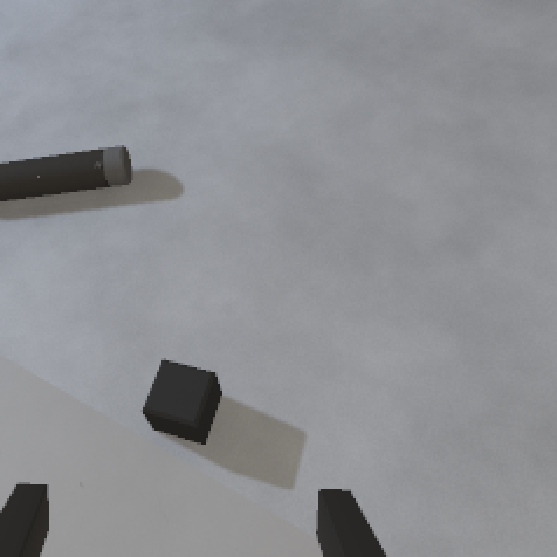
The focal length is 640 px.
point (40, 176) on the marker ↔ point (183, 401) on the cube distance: 13.6 centimeters.
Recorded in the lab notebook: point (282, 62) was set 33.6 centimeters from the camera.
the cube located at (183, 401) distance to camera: 21.4 centimeters.
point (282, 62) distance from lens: 33.6 centimeters.
